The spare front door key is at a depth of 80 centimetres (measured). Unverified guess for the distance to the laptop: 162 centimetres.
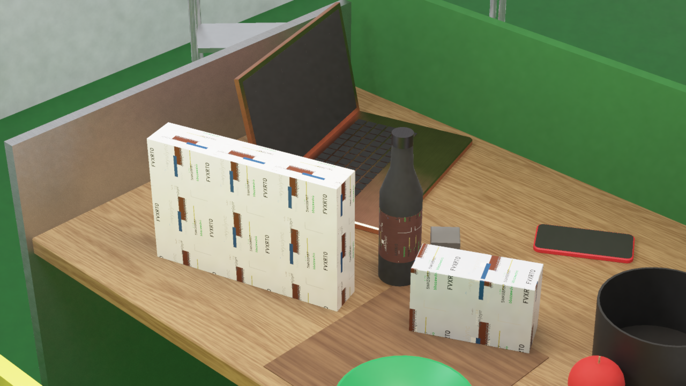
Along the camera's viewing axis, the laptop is 219 centimetres out.
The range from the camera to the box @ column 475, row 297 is 170 centimetres.
